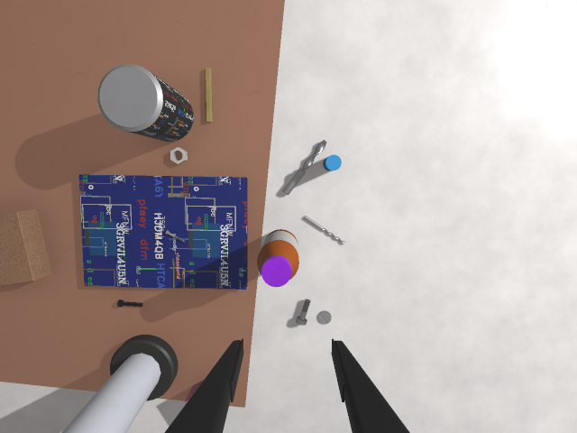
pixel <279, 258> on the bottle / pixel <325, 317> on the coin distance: 18.6 cm
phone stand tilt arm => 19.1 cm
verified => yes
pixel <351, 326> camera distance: 51.5 cm
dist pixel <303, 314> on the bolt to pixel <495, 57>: 42.1 cm
